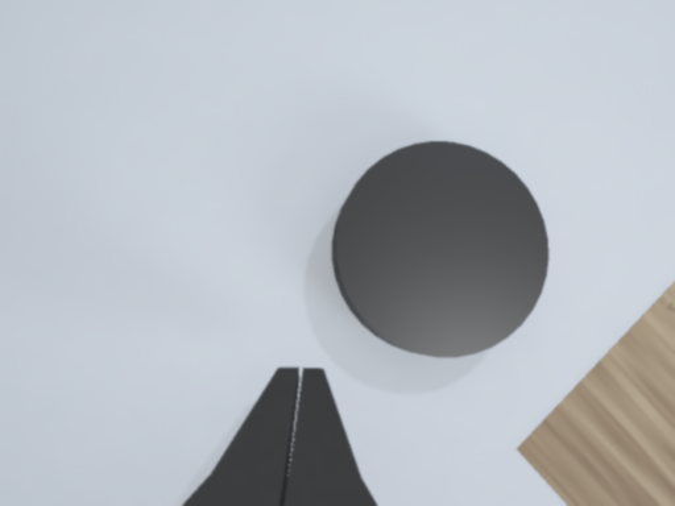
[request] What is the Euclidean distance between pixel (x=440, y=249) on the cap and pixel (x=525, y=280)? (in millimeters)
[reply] 22 mm
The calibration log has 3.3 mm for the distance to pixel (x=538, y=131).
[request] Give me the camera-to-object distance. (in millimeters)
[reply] 3.3 mm can't be right. It looks like about 154 mm.
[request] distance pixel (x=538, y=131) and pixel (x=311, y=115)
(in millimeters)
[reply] 63 mm
